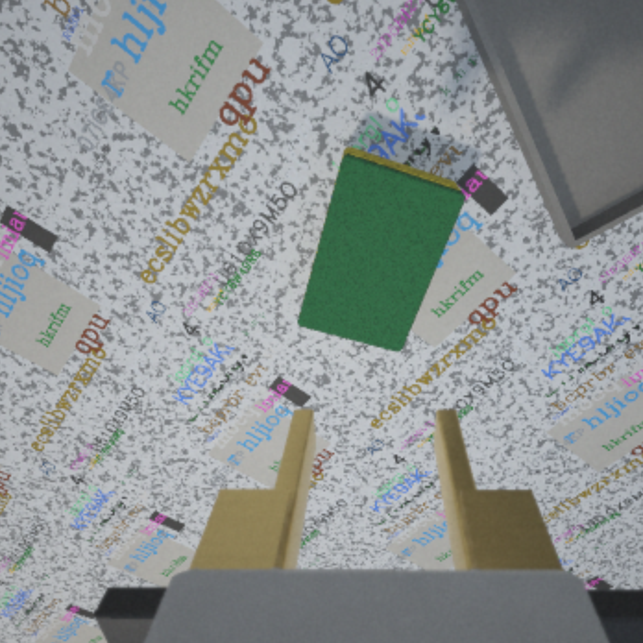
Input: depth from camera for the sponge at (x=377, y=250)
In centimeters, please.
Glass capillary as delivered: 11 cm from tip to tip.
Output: 23
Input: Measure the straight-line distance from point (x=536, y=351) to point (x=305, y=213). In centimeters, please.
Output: 16.9
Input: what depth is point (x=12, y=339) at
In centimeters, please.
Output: 31.1
